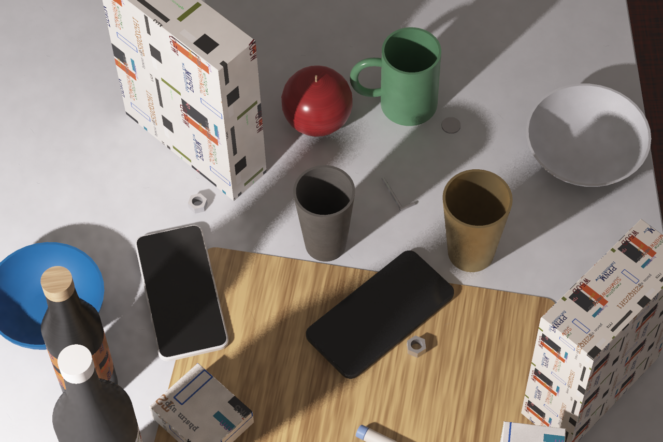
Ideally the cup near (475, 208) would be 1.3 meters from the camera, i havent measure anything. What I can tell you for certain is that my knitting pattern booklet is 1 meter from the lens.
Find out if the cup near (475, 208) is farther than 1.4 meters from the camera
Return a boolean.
true

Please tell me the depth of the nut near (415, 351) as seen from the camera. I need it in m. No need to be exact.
1.7 meters

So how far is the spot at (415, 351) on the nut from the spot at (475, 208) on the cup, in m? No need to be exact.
0.2 meters

